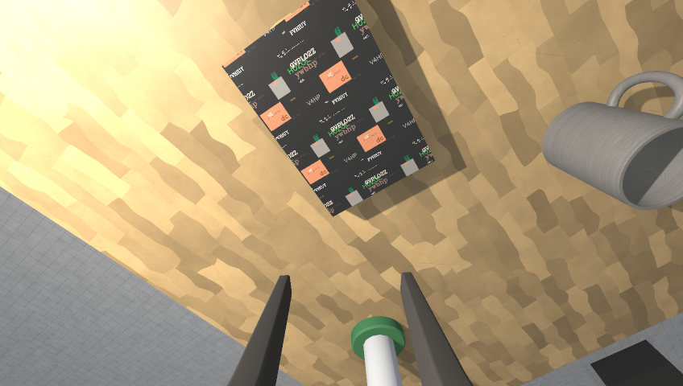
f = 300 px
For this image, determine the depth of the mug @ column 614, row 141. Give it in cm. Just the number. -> 27.3
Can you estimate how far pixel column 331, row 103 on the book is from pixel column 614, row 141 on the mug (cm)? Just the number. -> 26.8
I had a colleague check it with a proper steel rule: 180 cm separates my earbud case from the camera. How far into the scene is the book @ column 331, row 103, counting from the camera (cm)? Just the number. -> 30.1
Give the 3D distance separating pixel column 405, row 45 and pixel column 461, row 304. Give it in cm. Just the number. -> 39.6
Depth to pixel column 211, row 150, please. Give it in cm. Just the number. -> 35.5
